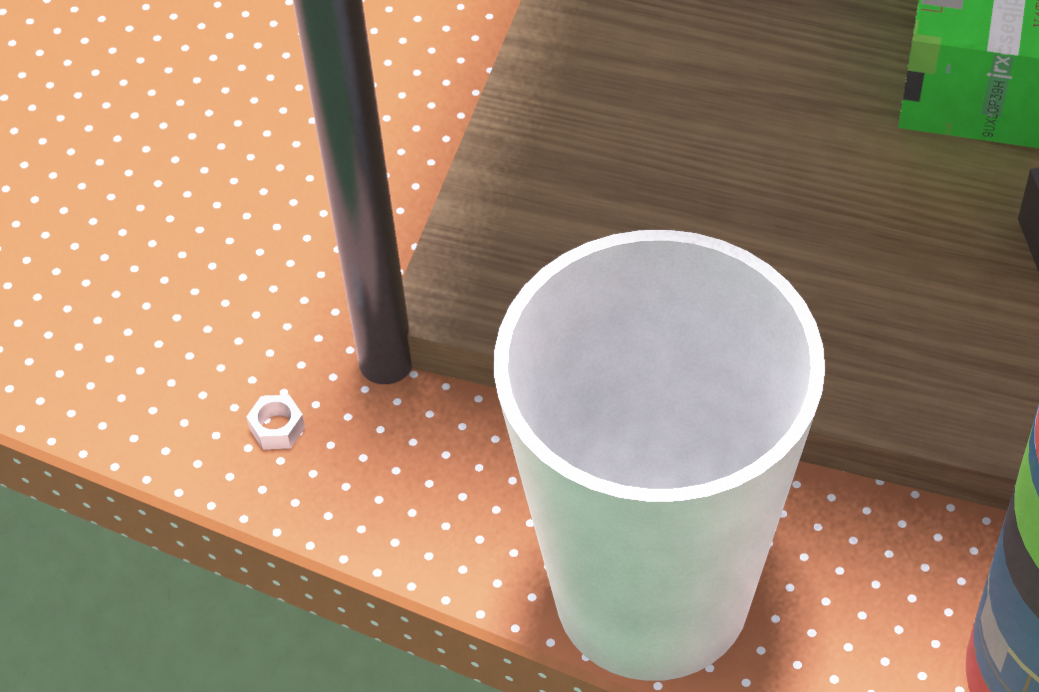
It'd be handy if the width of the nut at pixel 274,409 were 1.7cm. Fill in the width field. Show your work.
Distance ~ 56.6 cm
Endpoints: (248, 423), (303, 420)
Size in the image = sqrt((303 - 248)**2 + (423 - 420)**2) = 55 px
Focal length ~ 2140 px
Physical size = distance * size in the image / focal length = 56.6 * 55 / 2140 = 1.5 cm
